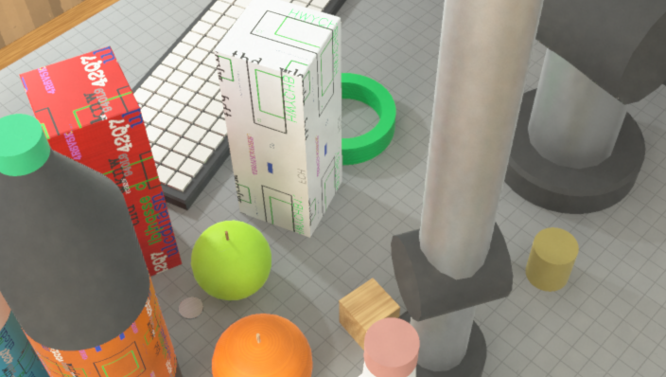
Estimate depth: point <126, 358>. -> 588 millimetres
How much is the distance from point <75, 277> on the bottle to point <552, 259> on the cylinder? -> 402 millimetres
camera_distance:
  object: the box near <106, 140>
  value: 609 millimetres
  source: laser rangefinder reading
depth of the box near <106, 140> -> 609 millimetres
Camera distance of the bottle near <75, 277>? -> 482 millimetres
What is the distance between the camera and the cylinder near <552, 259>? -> 703 millimetres
